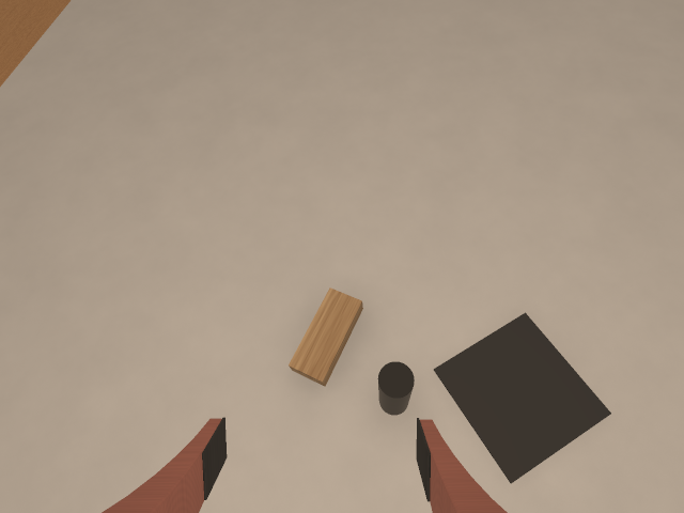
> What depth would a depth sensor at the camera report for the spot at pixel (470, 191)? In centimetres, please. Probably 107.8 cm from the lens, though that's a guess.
It's 46.9 cm away.
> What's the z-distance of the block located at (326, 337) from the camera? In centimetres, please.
Estimated at 38.2 cm.
